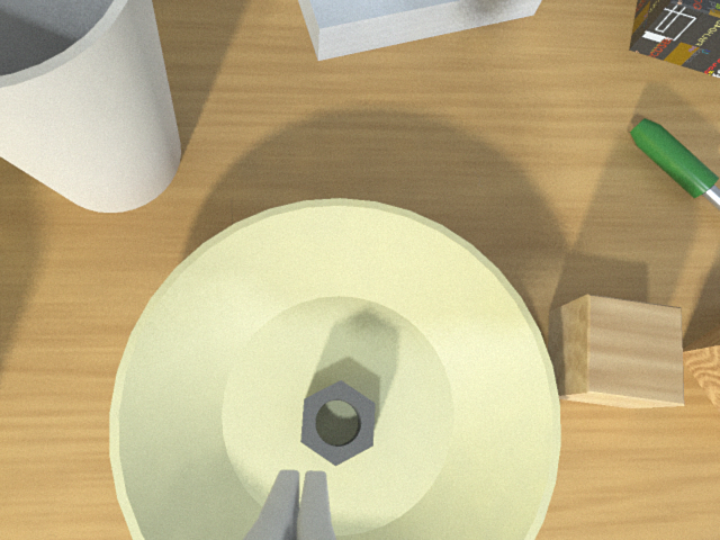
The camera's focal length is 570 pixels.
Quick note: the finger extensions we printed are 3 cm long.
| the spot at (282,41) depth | 26.1 cm |
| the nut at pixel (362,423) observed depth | 20.3 cm |
